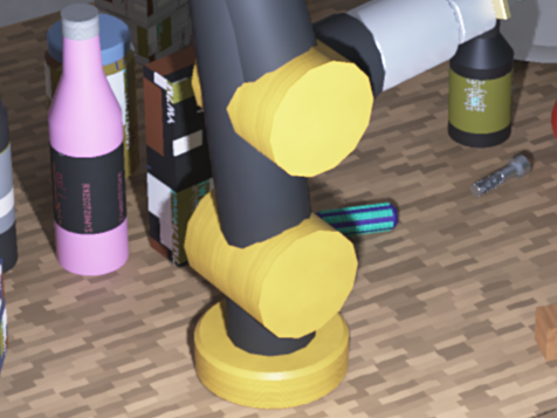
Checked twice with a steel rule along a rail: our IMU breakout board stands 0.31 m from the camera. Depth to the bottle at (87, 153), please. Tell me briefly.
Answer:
It's 2.42 m away.
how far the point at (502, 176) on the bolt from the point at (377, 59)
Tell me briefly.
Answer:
It's about 0.39 m.
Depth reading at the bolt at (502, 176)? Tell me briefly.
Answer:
I'd estimate 2.58 m.
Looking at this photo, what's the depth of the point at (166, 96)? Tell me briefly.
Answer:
I'd say 2.4 m.
